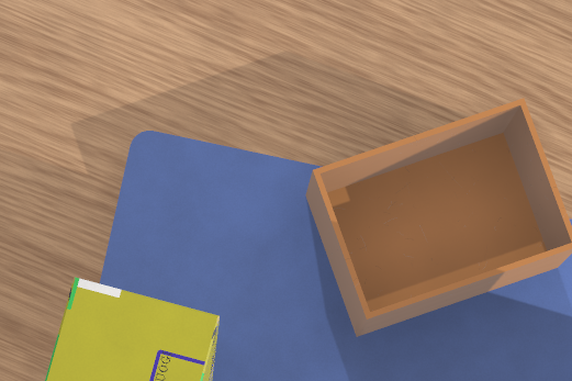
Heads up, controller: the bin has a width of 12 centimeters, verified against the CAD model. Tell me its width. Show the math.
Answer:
Physical span = 12.0 cm (as stated)
Answer: 12.0 cm
